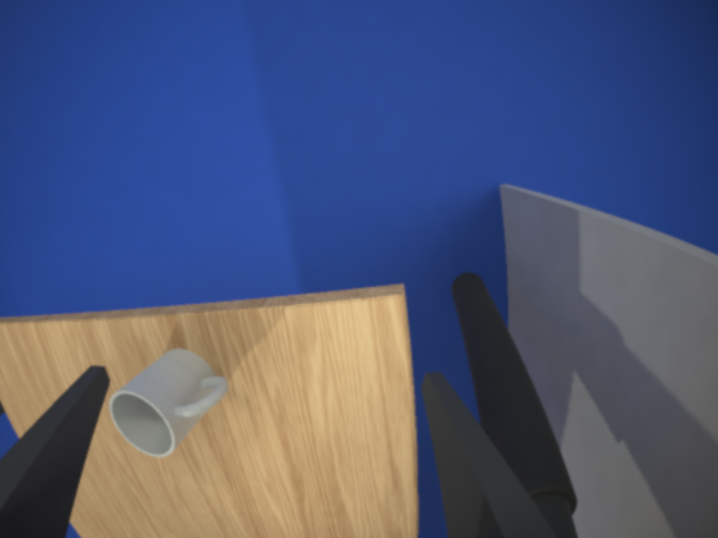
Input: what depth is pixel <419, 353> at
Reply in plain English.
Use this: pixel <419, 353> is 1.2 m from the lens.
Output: It's 1.2 m away.
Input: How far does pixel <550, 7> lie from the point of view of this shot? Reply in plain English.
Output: The camera is 0.86 m from pixel <550, 7>.
